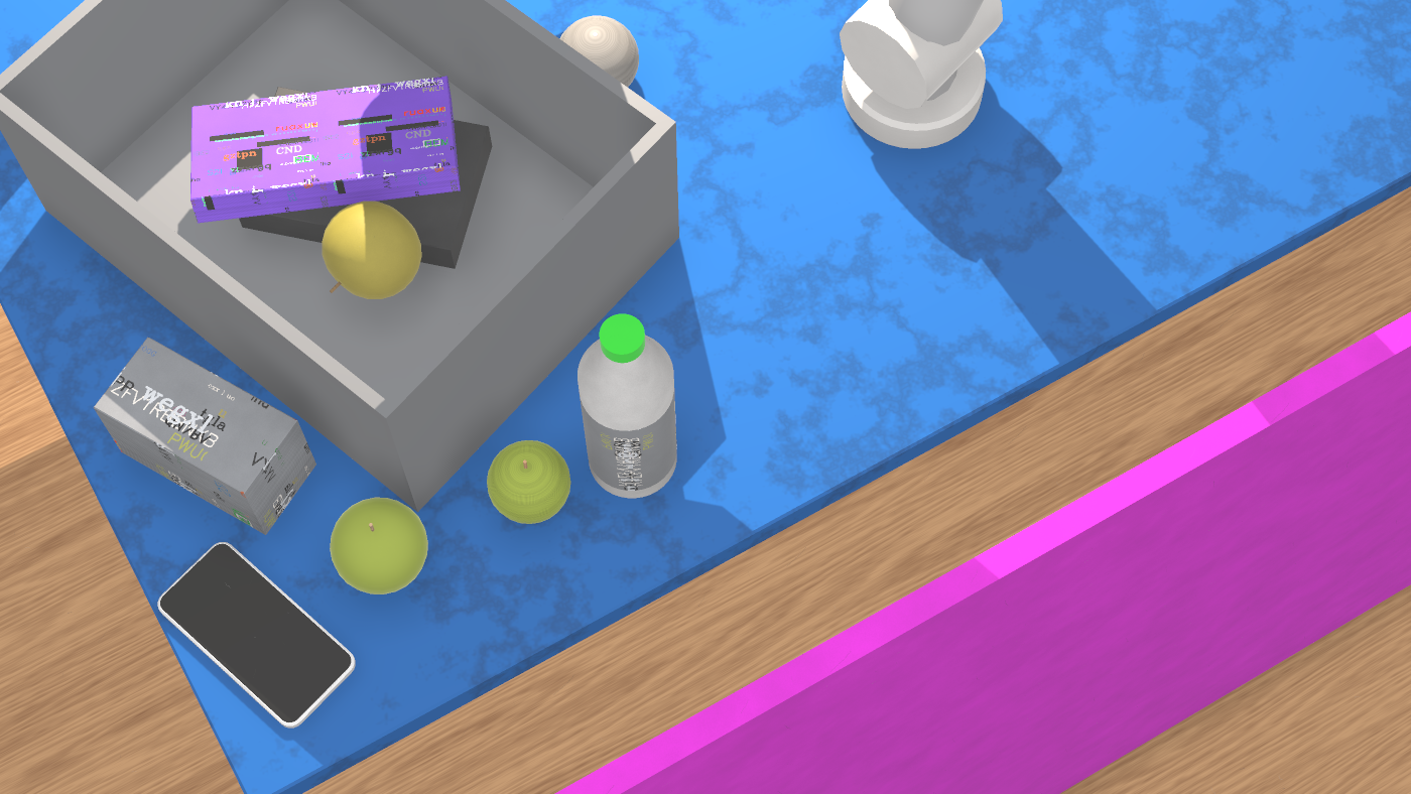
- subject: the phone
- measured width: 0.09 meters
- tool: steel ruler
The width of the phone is 0.09 meters.
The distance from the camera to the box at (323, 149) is 2.09 meters.
